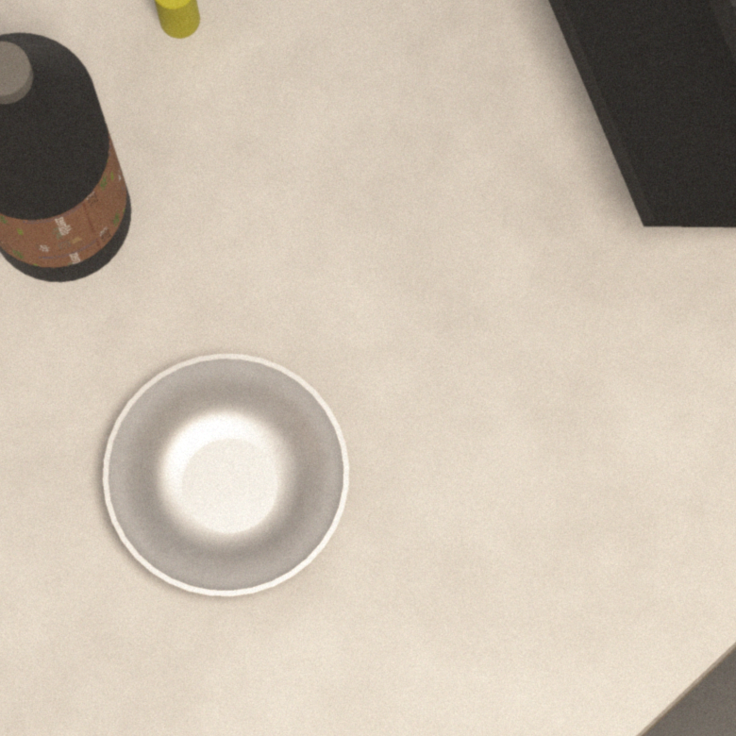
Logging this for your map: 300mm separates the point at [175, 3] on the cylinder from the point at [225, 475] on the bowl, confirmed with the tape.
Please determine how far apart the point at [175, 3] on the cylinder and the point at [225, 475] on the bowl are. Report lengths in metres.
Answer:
0.3 m
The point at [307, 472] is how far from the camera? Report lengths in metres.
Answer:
about 2.41 m
